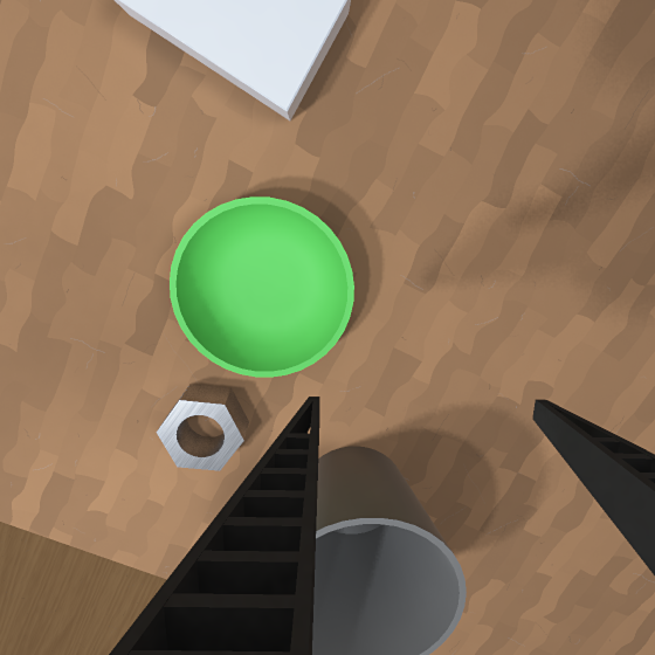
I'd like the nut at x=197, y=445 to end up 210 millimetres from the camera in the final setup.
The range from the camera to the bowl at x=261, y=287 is 229 millimetres.
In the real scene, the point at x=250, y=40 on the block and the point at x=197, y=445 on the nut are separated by 192 millimetres, point to point.
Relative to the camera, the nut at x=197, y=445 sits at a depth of 247 millimetres.
